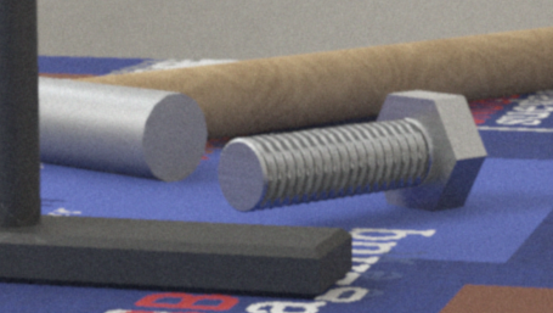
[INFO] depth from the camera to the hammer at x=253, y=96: 0.768 m
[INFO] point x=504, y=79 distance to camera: 0.868 m
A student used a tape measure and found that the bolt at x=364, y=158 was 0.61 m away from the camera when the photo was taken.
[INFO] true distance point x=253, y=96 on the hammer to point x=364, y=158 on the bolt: 0.161 m
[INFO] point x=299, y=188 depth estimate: 0.597 m
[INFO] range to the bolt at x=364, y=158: 0.61 m
